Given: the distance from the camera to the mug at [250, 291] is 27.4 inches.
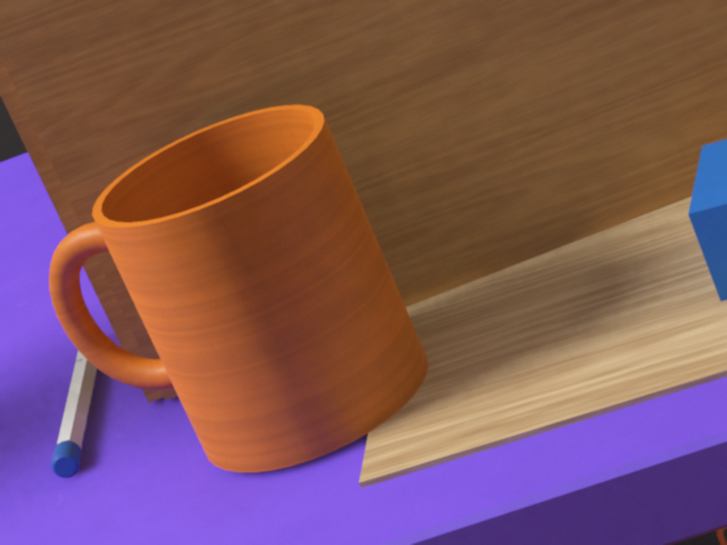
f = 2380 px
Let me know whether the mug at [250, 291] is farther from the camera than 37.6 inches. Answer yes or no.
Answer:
no
